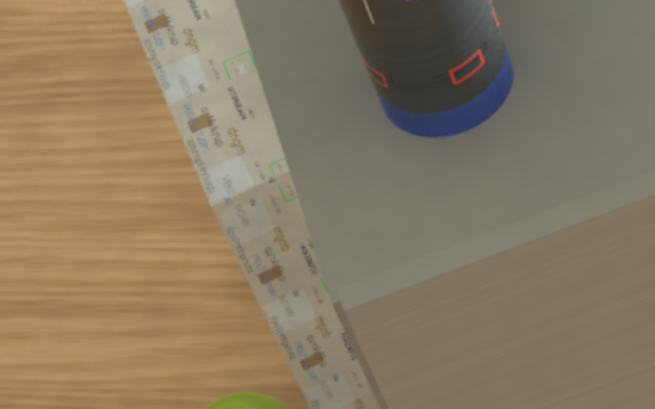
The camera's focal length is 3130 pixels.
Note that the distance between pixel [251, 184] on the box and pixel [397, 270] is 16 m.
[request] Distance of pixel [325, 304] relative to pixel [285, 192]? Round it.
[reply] approx 4 inches
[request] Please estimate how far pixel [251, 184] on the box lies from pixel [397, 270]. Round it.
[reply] It looks closer to 16 inches, so I'd double-check that 16 m.
